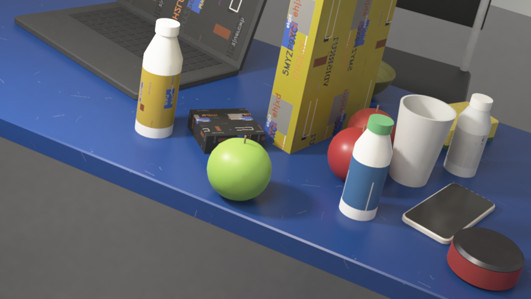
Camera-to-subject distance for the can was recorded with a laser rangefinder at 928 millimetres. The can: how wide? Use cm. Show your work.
Distance from the camera = 92.8 cm (as stated)
Edge pixels: (450, 247), (520, 271)
Size in pixels = √((520 − 450)² + (271 − 247)²) = 74 px
Focal length ≈ 810 px
Physical size = distance from the camera × size in pixels / focal length = 92.8 × 74 / 810 = 8.5 cm
